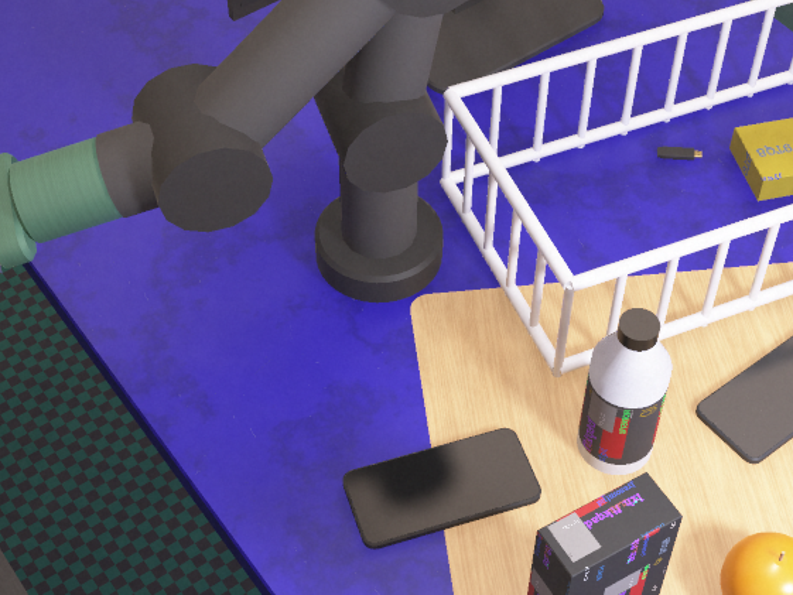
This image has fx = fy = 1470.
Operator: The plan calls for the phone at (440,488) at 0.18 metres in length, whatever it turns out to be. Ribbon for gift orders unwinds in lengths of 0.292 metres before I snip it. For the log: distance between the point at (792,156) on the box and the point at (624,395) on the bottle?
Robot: 0.385 metres
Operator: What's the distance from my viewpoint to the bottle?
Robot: 1.074 metres
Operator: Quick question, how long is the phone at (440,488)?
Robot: 0.144 metres
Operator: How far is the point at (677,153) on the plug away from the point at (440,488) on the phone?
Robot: 0.432 metres
